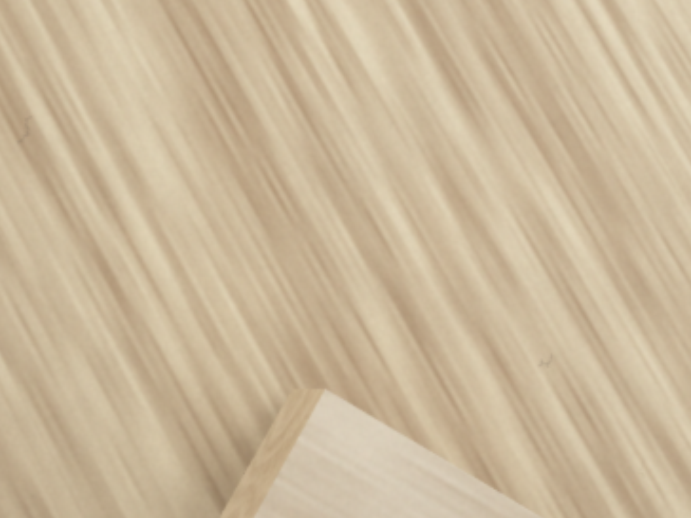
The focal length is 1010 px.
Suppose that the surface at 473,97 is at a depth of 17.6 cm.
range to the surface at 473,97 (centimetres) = 17.6
